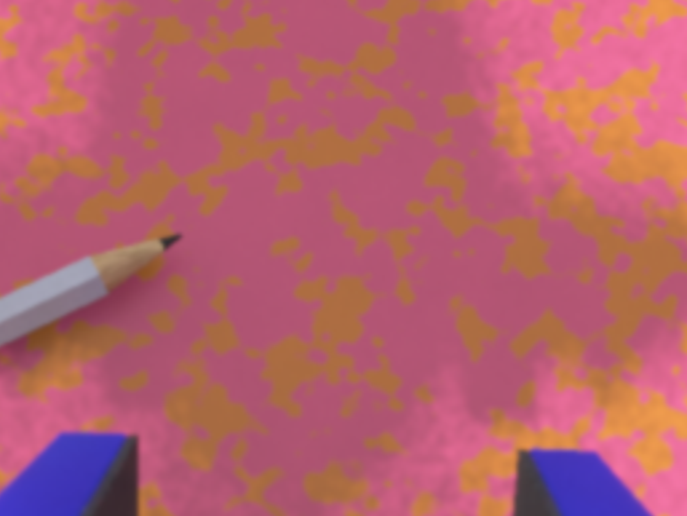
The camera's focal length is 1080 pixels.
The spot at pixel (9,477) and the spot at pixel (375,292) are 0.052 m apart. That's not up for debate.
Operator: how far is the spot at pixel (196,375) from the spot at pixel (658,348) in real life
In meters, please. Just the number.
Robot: 0.06
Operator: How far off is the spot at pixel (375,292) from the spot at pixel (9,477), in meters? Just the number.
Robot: 0.052
